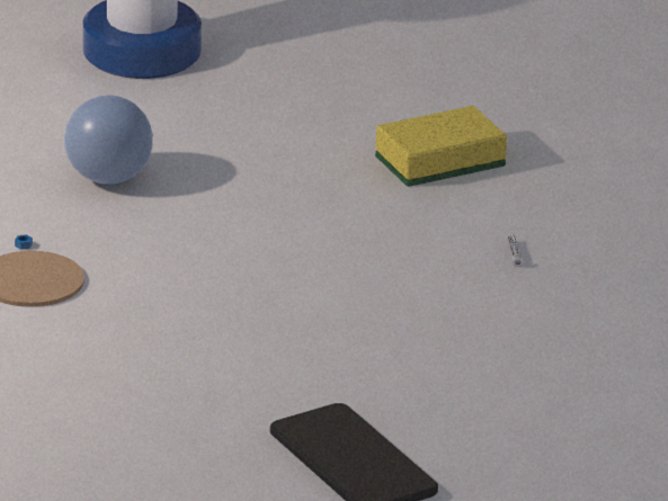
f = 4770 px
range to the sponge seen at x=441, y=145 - 4.01 metres
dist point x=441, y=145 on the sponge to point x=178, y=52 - 0.29 metres
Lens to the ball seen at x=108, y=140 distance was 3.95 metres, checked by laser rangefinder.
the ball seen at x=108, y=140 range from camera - 3.95 metres
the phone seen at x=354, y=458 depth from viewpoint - 3.61 metres
